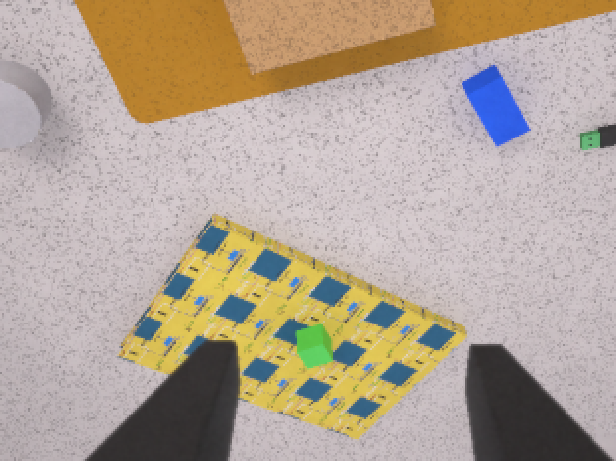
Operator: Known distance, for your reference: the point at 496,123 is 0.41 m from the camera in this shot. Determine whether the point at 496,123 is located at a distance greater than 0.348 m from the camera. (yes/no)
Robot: Yes.
